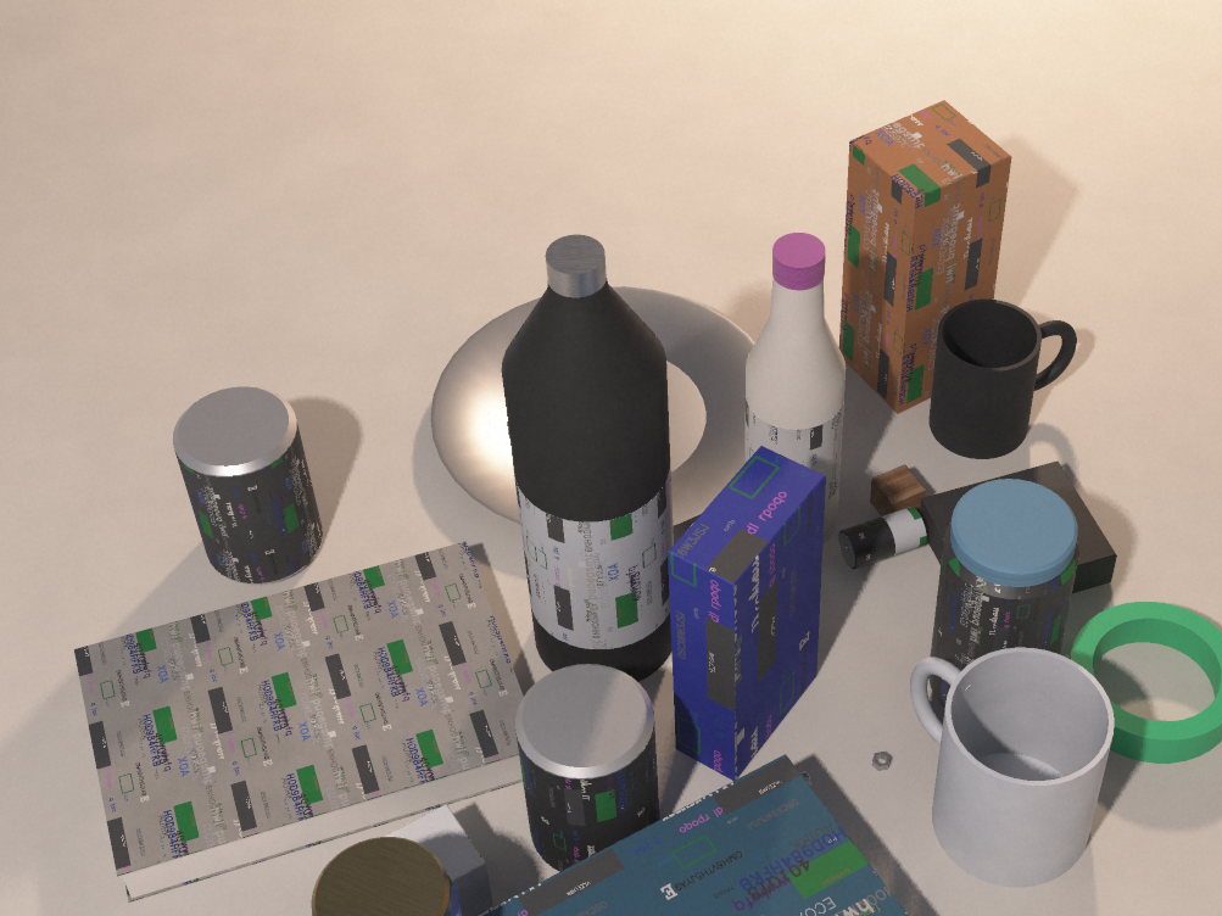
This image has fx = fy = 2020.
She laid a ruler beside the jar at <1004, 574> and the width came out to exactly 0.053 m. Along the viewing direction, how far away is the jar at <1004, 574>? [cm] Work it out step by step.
Actual size ≈ 5.3 cm (from the question)
Edge pixels: (941, 569), (1072, 584)
Size in pixels = sqrt((1072 - 941)^2 + (584 - 569)^2) = 132 px
Distance from the camera = focal length * actual size / size in pixels = 2020 * 5.3 / 132 = 81.1 cm
